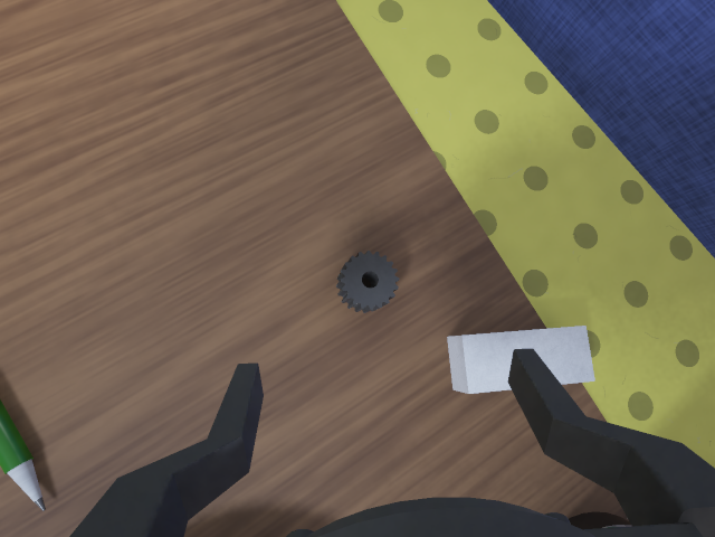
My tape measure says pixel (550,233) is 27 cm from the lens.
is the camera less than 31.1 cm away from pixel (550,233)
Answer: yes
